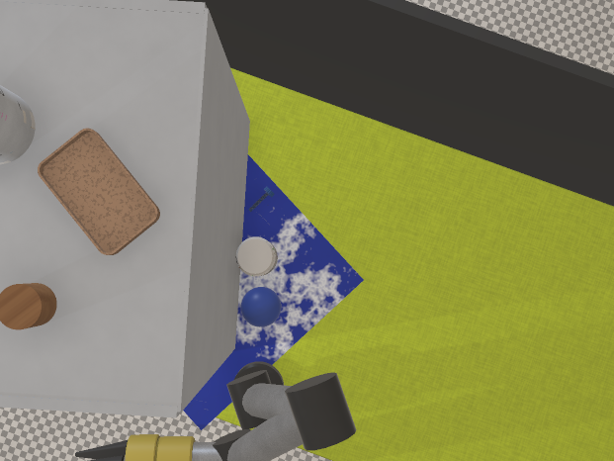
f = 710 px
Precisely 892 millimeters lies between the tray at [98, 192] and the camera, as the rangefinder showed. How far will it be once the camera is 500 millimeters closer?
392 millimeters
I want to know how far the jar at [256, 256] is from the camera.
1444 millimeters
